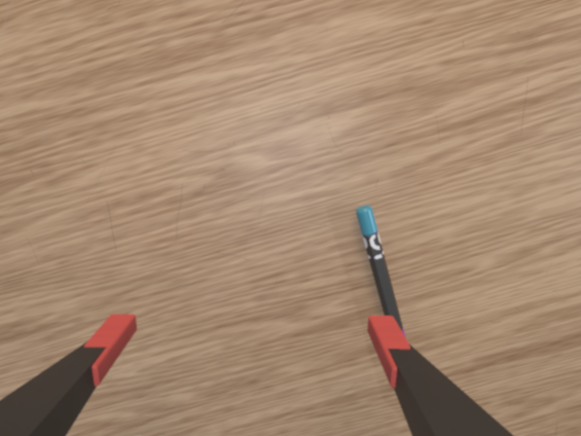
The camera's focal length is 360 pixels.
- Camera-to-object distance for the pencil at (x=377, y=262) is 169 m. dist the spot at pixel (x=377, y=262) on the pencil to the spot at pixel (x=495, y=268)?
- Just about 62 mm.
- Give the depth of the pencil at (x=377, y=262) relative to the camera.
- It looks closer to 169 mm, so I'd double-check that 169 m.
